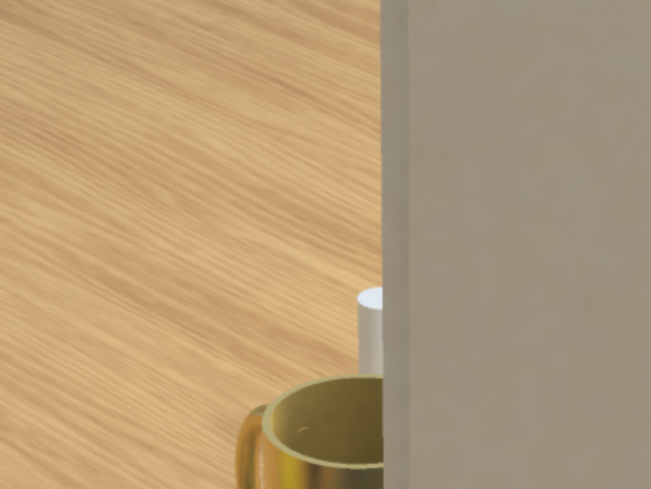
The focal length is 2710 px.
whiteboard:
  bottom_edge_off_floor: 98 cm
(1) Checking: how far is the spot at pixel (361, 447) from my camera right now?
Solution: about 104.8 cm
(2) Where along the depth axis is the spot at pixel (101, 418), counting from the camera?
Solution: about 123.7 cm
